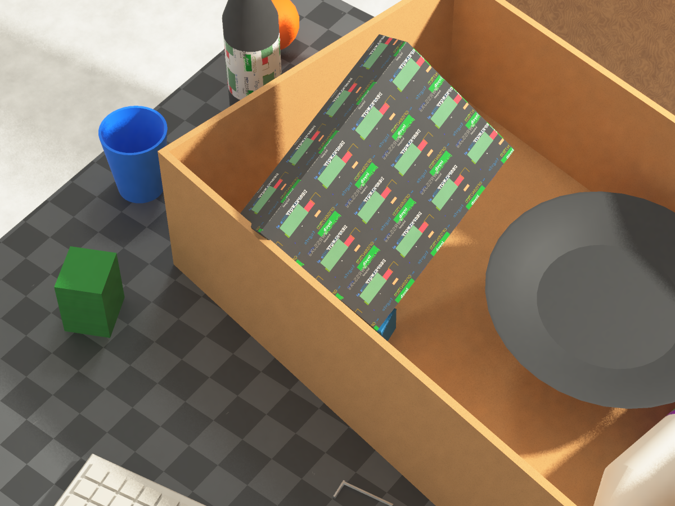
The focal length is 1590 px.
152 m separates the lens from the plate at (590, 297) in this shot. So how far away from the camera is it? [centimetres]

It looks closer to 152 cm, so I'd double-check that 152 m.

